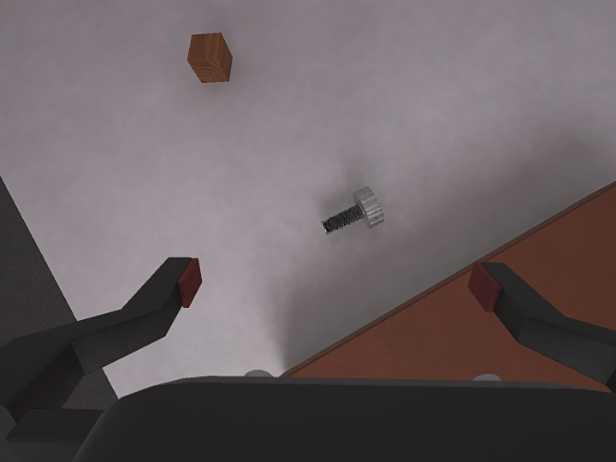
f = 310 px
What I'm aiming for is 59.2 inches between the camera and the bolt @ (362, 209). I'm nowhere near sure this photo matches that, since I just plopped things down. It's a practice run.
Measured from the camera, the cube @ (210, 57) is 8.8 inches away.
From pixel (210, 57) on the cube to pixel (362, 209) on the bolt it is 6.1 inches.
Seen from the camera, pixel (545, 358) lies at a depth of 5.1 inches.
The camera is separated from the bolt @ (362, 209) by 7.3 inches.
